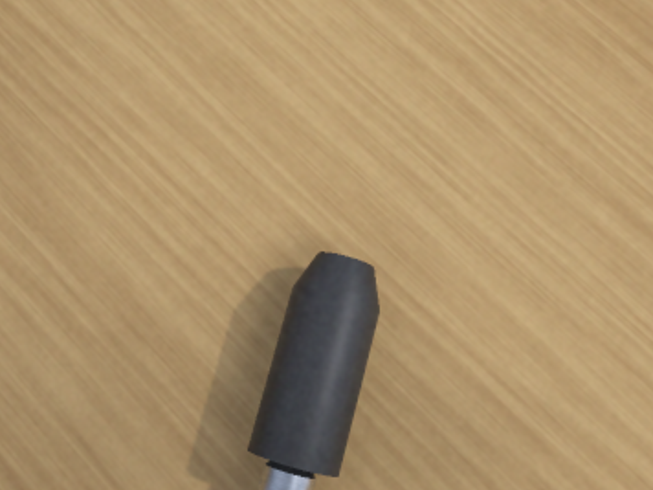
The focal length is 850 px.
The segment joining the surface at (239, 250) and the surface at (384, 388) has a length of 4 cm.
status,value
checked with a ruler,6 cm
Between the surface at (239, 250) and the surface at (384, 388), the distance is 6 cm.
